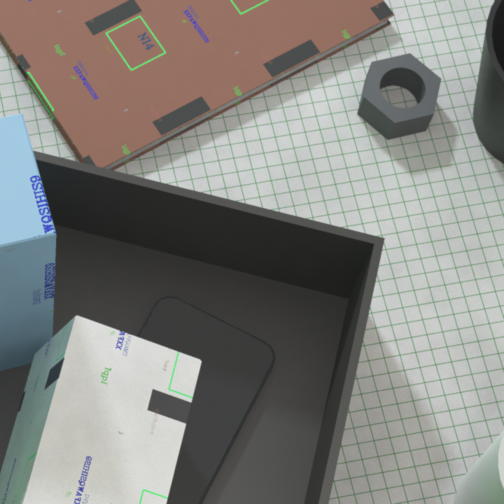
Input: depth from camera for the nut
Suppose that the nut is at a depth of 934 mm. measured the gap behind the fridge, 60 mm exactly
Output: 934 mm
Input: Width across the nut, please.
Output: approximately 40 mm
